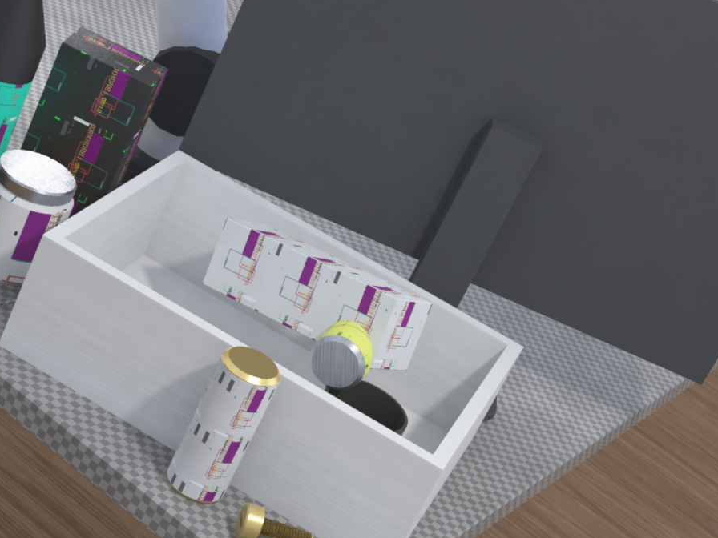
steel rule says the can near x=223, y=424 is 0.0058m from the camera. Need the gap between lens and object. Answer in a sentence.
0.0058m can't be right. It looks like about 1.51m.
